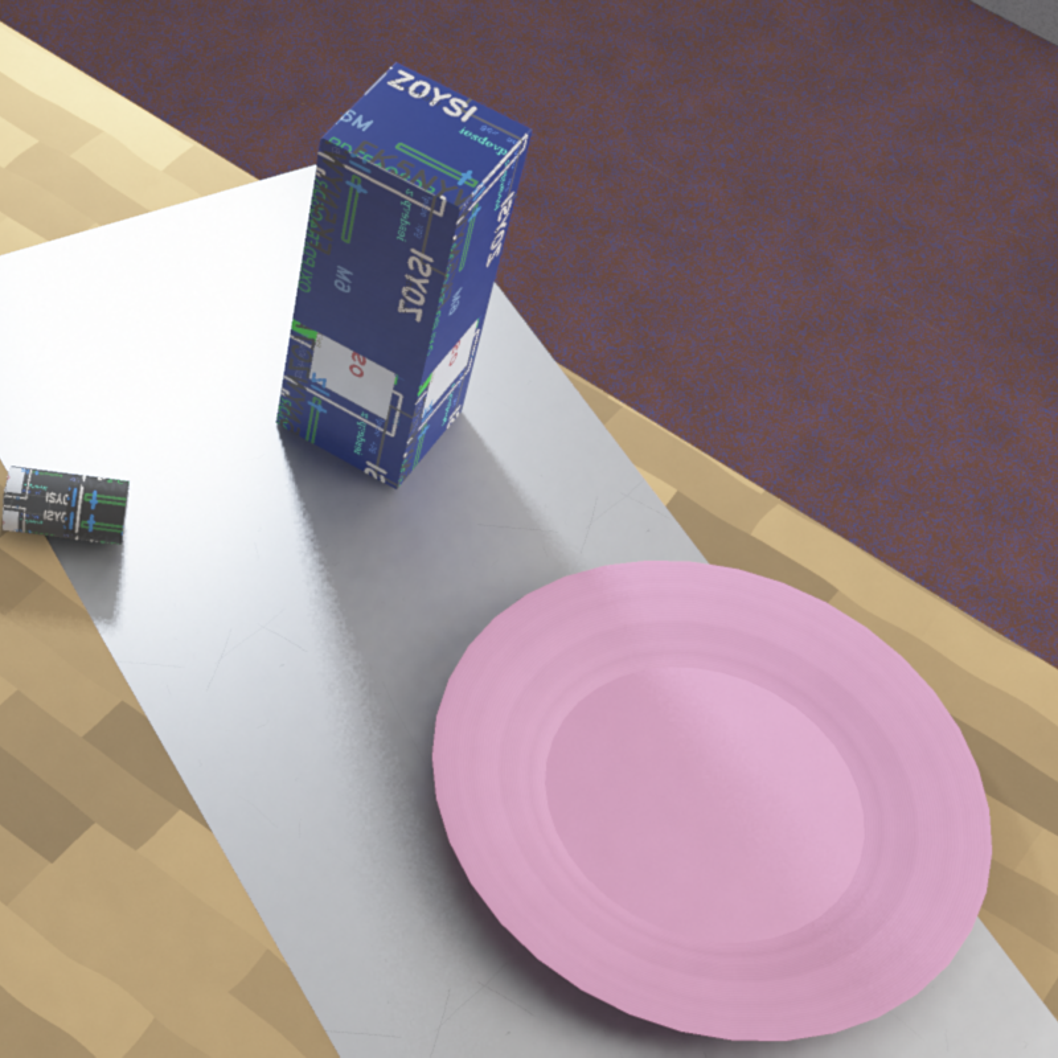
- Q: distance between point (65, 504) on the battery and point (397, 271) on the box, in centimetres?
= 20.1
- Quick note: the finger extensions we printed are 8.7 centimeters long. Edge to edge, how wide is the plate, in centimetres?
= 26.6
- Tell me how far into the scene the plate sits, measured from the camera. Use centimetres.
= 115
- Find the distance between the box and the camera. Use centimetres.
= 115.1
